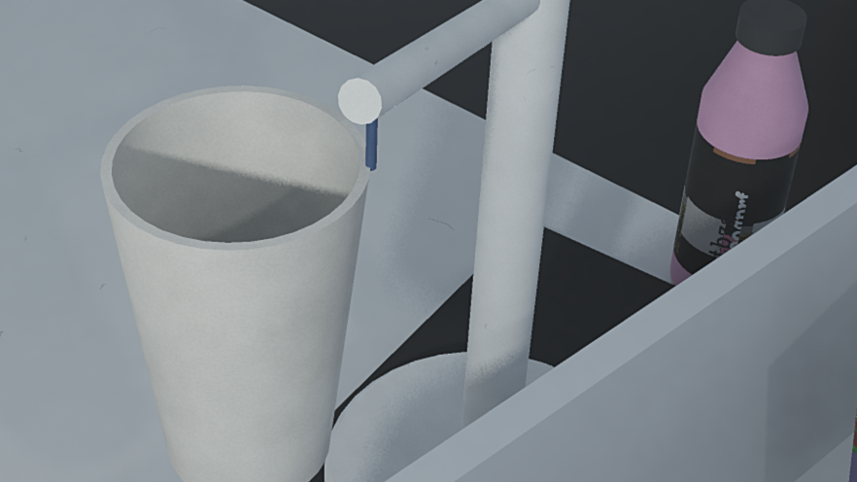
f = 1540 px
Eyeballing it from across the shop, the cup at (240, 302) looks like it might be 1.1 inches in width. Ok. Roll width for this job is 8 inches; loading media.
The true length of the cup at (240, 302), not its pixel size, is 4.9 inches.
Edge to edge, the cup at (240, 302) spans 2.5 inches.
